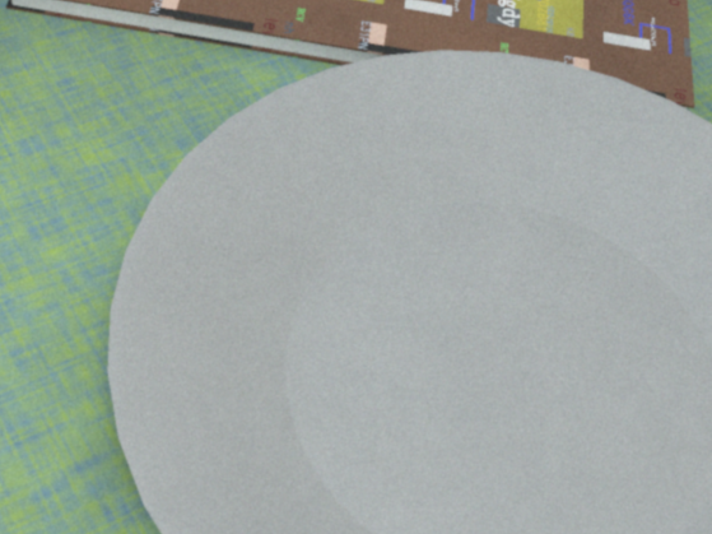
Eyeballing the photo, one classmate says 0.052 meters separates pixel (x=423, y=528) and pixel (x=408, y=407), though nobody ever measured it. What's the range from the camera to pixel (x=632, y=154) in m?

0.414

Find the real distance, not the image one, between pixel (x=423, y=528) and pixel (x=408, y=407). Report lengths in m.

0.038

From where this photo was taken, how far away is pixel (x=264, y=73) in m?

0.437

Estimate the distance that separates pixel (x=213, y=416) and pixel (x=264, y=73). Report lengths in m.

0.147

